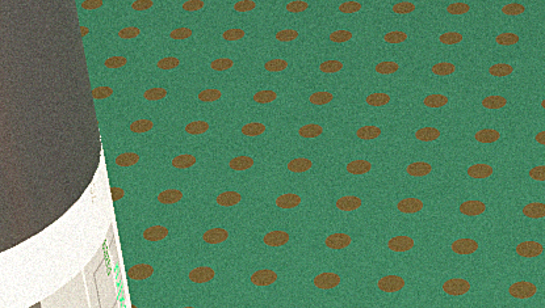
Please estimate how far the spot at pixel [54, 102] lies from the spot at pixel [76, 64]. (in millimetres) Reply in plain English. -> About 14 mm apart.
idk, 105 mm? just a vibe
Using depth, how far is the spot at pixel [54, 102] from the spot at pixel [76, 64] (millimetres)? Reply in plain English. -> Straight line: 14 mm.
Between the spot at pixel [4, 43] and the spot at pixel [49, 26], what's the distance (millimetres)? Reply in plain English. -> approx 16 mm
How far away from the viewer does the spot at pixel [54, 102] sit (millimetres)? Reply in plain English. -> Depth: 493 mm.
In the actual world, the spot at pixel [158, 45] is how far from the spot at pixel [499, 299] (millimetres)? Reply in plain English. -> 533 mm or so.
